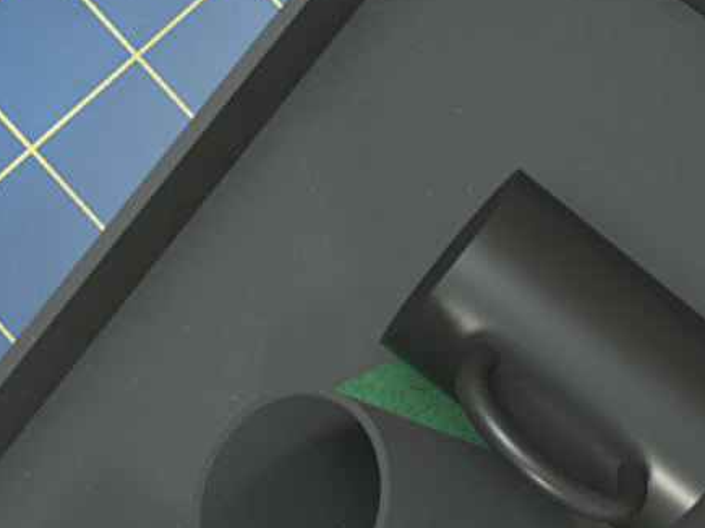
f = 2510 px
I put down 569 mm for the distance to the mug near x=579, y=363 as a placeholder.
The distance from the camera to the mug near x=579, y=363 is 781 mm.
